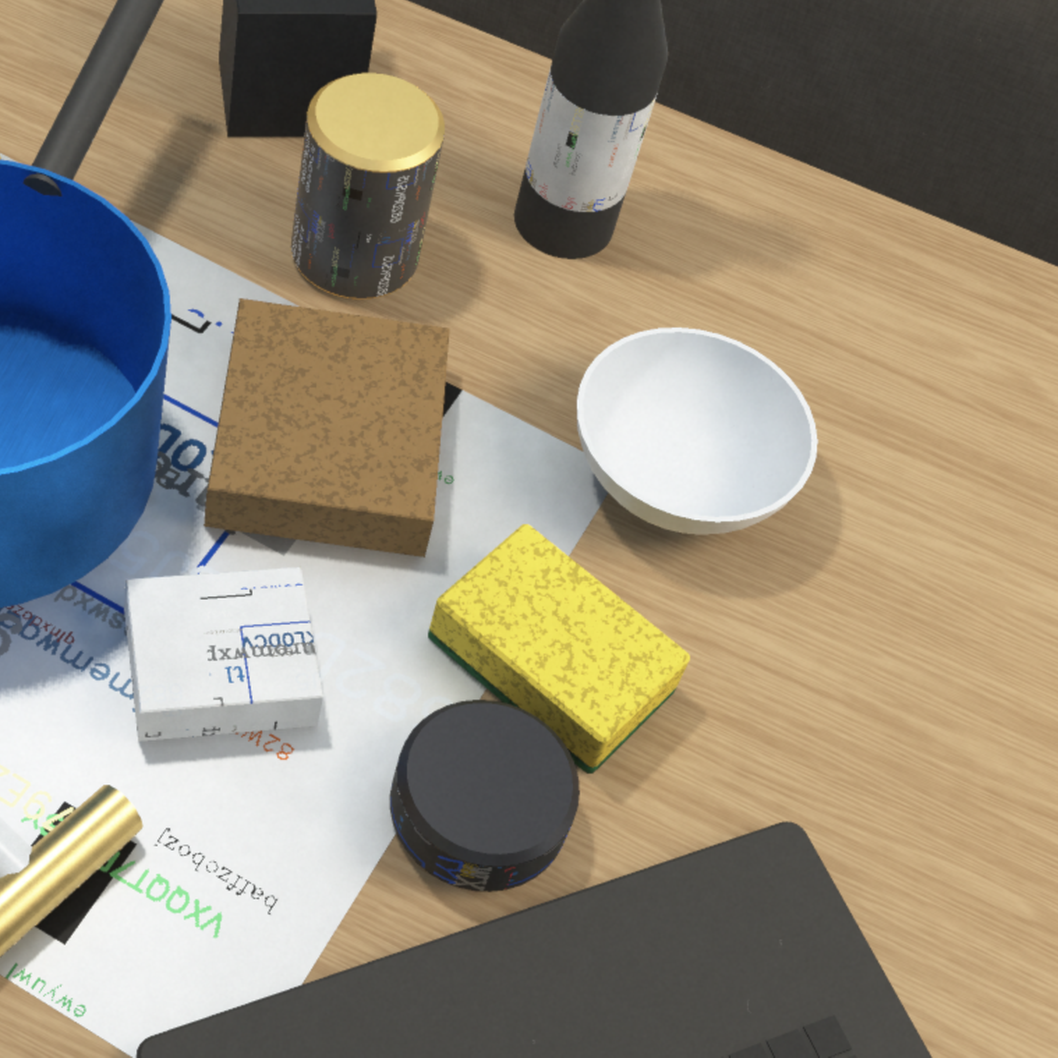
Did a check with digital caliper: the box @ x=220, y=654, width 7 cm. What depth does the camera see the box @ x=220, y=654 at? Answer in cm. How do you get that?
Actual size ≈ 7.0 cm (your figure)
Opposite edges: (130, 660), (313, 644)
Apparent size = √((313 - 130)² + (660 - 644)²) = 184 px
Focal length ≈ 2010 px
Distance from the camera = focal length · actual size / apparent size = 2010 · 7.0 / 184 = 76.5 cm
